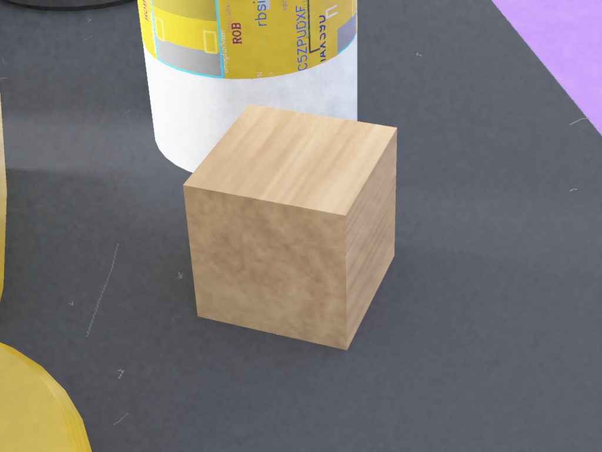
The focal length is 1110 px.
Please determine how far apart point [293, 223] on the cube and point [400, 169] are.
10.3cm
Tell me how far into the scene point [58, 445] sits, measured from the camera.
23.9cm
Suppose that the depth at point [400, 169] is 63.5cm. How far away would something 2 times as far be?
127cm
